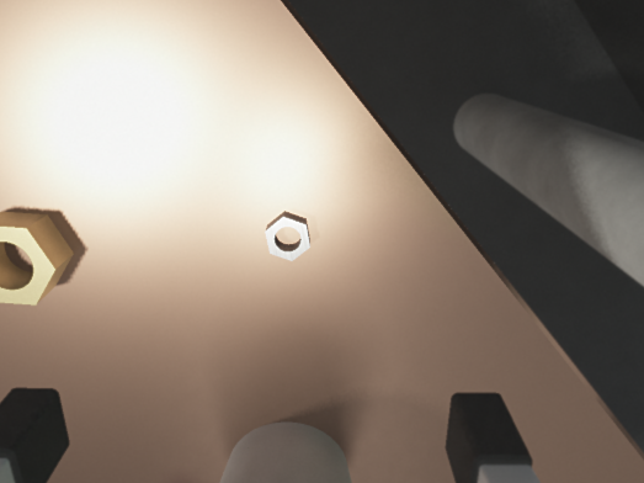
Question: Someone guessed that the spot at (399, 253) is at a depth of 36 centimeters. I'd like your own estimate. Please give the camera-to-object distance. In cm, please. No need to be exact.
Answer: 22 centimeters.

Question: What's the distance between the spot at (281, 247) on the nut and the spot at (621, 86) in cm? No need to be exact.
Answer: 76 centimeters.

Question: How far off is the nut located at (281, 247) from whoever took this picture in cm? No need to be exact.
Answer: 21 centimeters.

